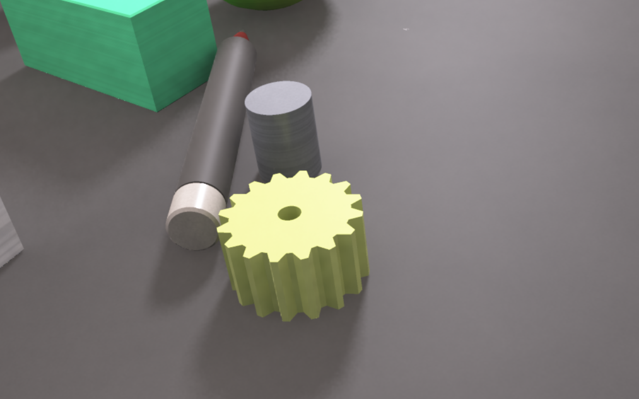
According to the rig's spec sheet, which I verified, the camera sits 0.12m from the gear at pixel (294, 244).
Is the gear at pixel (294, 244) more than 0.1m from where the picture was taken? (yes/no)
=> Yes.
